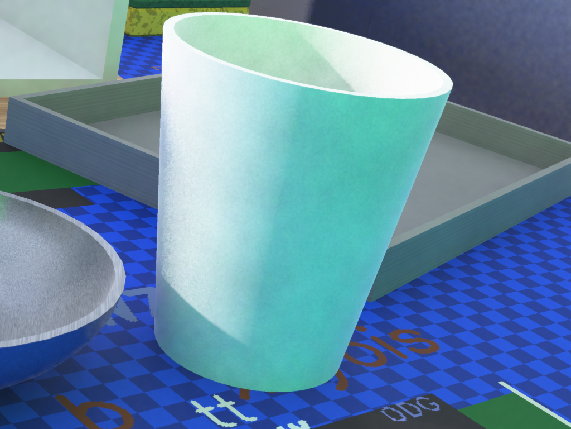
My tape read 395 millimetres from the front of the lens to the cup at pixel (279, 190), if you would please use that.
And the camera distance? 395 millimetres
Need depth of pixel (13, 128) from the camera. 622 millimetres
